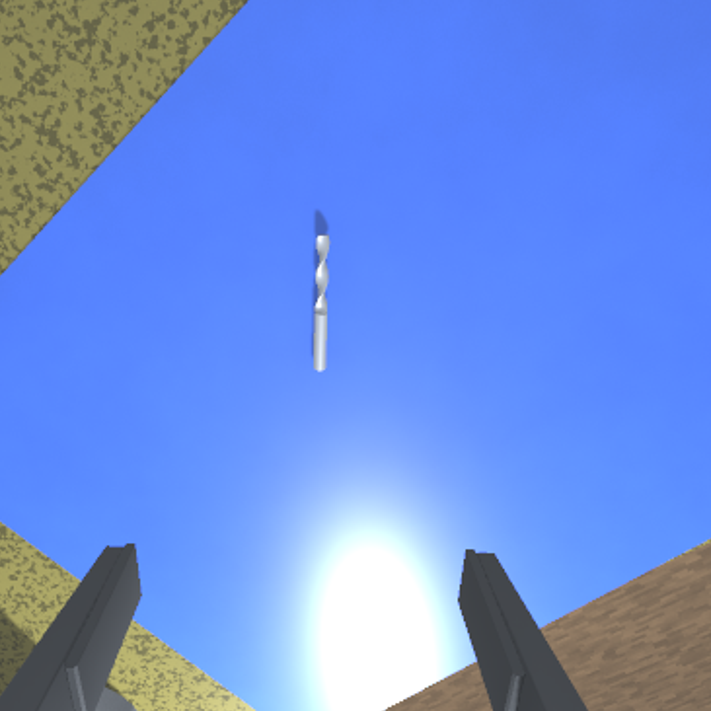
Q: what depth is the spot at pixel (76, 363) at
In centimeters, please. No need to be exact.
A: 21 cm
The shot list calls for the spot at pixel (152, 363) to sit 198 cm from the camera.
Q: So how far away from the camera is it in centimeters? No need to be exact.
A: 21 cm
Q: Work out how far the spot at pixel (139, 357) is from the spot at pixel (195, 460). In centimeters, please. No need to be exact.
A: 6 cm
